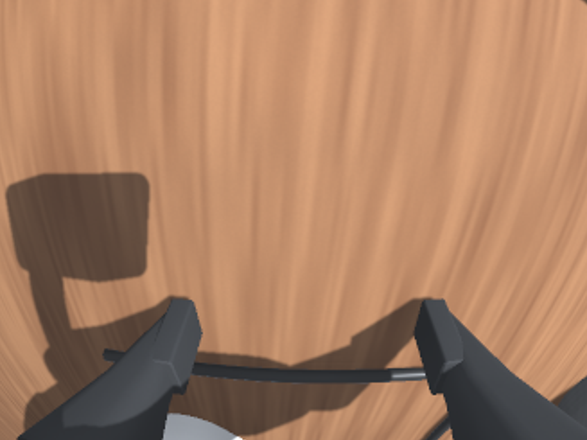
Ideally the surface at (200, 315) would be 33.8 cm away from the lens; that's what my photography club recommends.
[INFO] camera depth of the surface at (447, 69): 7.1 cm
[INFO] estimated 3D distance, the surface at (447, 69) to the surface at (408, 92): 1.1 cm
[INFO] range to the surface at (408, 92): 7.4 cm
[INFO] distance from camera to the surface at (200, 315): 11.2 cm
